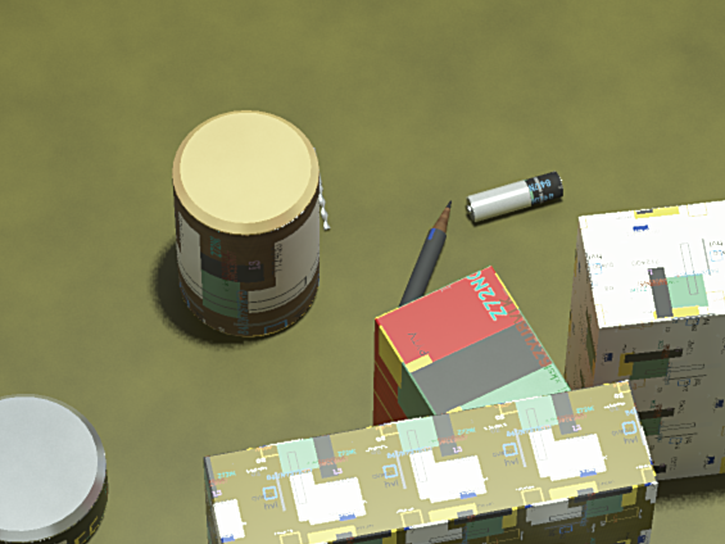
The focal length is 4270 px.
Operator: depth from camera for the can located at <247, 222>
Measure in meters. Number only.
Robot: 2.13
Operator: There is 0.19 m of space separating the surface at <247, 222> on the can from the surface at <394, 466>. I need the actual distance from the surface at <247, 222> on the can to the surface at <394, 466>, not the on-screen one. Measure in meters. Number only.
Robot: 0.19
